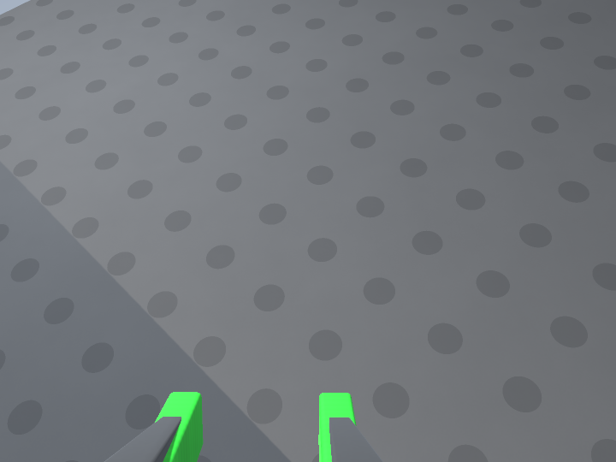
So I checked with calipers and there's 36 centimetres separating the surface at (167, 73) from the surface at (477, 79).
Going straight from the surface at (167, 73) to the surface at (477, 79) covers 36 centimetres.
